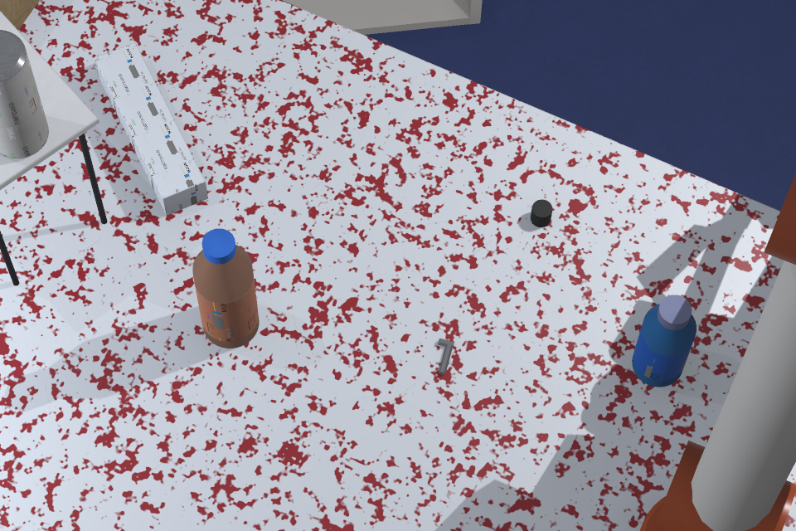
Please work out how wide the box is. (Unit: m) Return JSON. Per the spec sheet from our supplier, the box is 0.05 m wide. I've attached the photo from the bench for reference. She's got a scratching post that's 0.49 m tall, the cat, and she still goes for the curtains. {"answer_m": 0.05}
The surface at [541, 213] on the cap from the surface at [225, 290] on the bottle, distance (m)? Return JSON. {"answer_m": 0.35}
